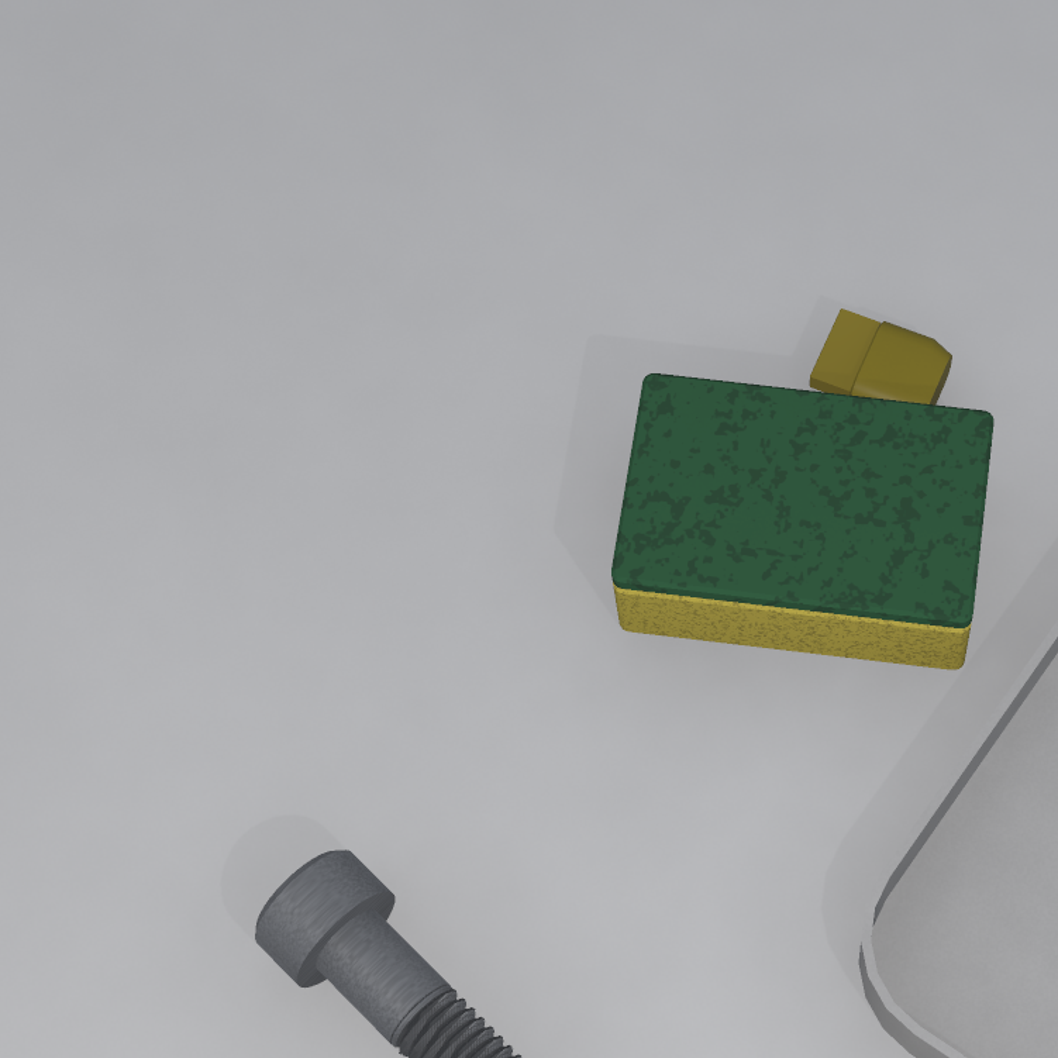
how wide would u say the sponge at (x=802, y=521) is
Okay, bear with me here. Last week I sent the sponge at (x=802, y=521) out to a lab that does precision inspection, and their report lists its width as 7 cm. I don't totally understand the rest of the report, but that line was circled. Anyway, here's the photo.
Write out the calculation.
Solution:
Physical span = 7.0 cm (as stated)
There's nothing to calculate: the width is 7.0 cm.
